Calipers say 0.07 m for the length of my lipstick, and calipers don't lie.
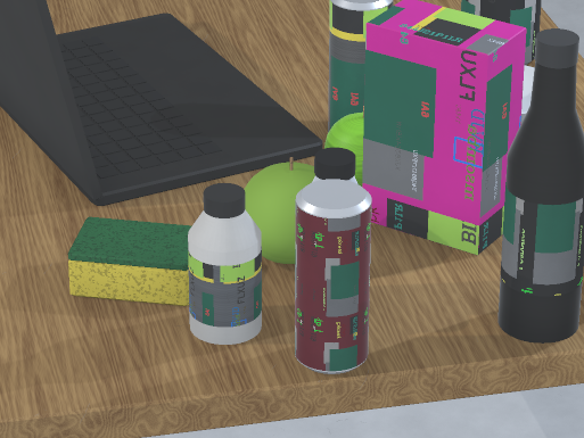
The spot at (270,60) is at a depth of 2.07 m.
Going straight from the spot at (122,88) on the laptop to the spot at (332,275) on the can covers 0.49 m.
